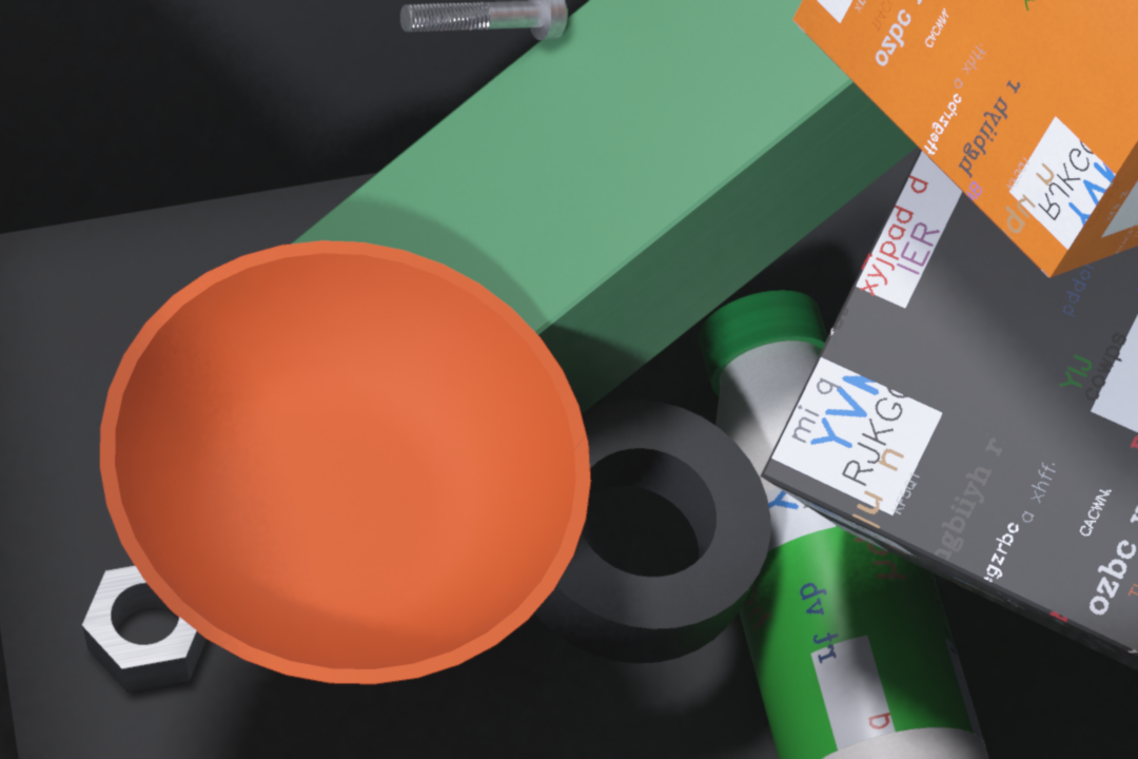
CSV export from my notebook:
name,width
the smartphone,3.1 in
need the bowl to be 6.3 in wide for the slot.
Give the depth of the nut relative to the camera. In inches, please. 29.7 in
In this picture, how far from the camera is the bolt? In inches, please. 27.6 in
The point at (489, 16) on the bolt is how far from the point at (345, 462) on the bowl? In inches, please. 4 in
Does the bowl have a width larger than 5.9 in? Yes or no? no
